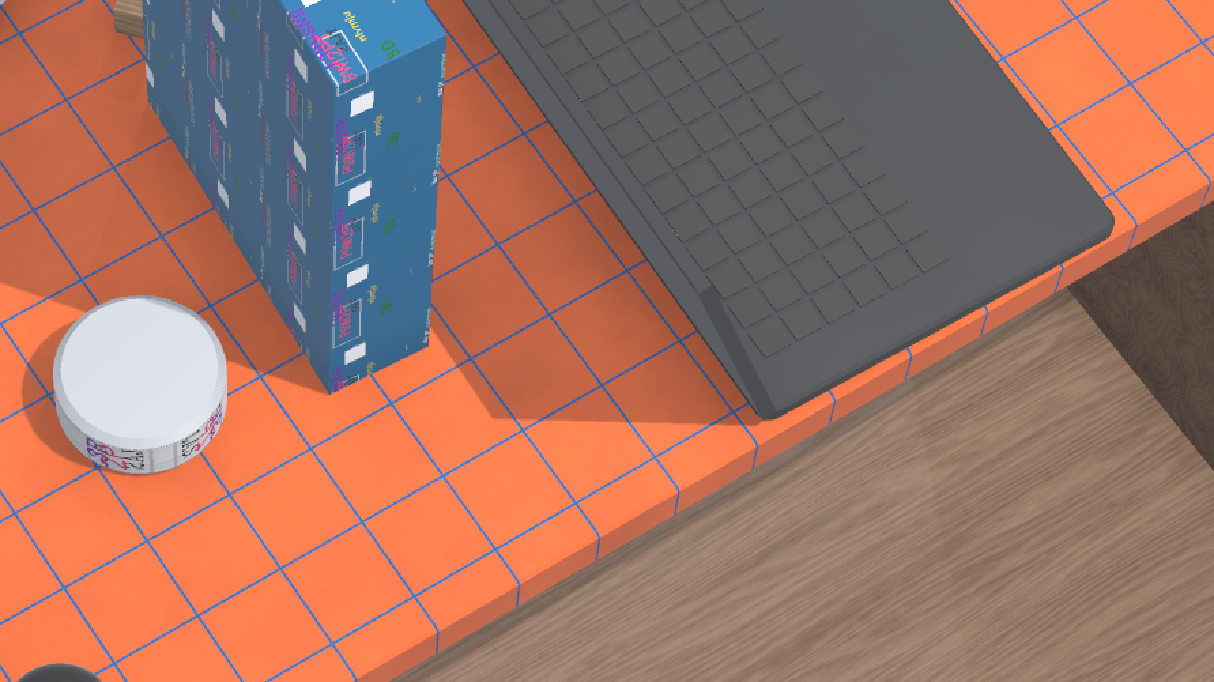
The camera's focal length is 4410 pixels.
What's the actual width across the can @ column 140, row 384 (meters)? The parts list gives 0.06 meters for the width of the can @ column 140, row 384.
0.06 meters
